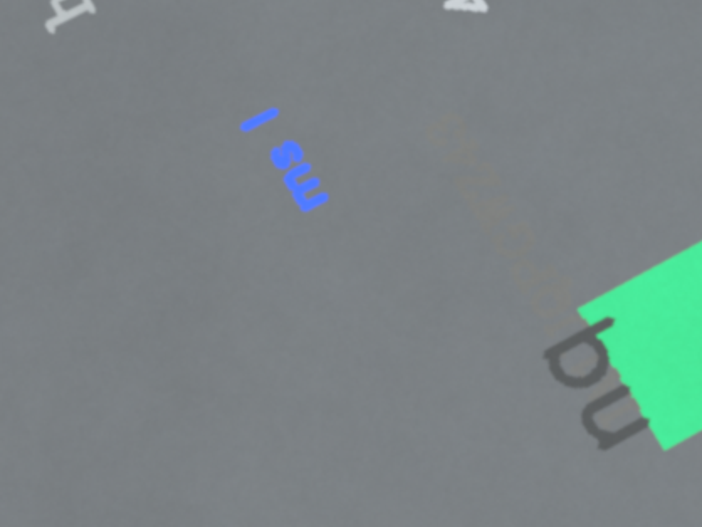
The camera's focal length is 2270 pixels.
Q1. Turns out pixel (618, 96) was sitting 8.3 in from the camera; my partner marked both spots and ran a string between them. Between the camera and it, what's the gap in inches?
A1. 8.3 in

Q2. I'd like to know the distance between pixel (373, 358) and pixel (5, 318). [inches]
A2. about 1.3 in

